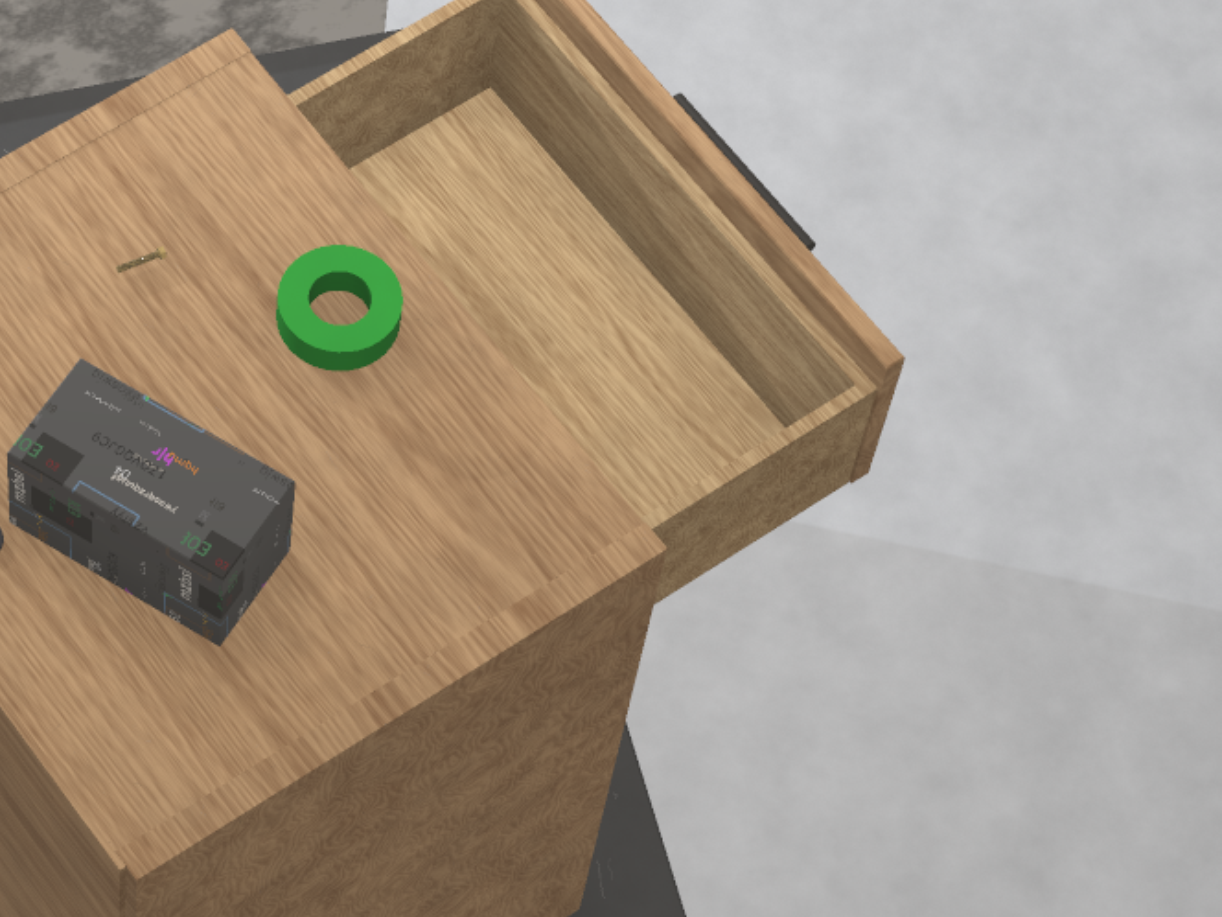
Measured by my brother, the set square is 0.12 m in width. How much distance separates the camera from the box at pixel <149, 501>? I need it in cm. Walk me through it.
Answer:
Real size ≈ 9.1 cm
Endpoints: (103, 577), (194, 424)
Size in the image = √((194 − 103)² + (577 − 424)²) = 178 px
Focal length ≈ 4290 px
Distance = focal length × real size / size in the image = 4290 × 9.1 / 178 = 219.3 cm
